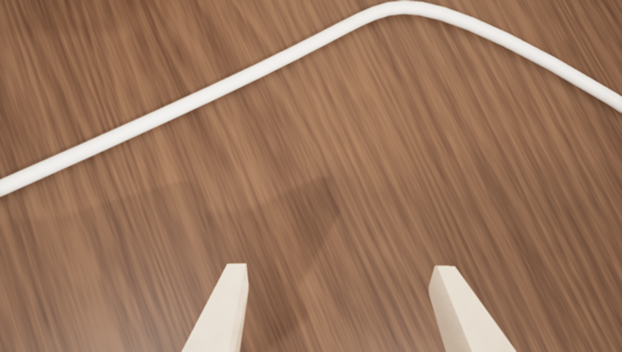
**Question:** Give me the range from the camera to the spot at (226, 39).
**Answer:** about 158 mm

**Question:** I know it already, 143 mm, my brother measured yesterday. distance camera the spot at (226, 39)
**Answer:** 143 mm

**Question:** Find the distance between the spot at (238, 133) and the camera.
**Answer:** about 136 mm

